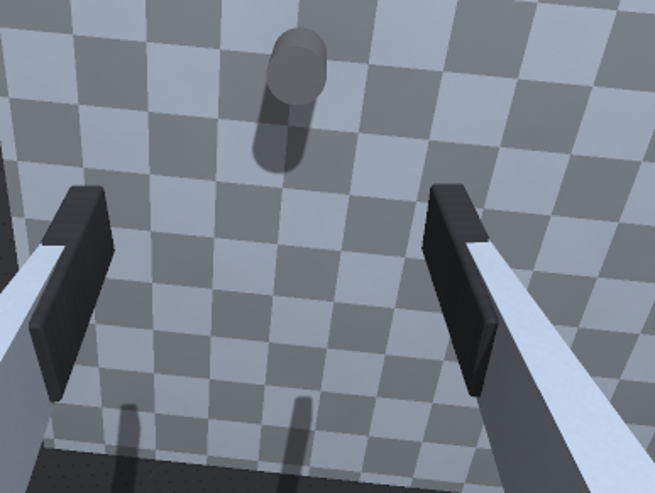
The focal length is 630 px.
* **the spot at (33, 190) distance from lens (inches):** 9.8
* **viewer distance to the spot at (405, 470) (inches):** 13.3
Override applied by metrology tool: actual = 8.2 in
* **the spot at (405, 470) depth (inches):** 8.2
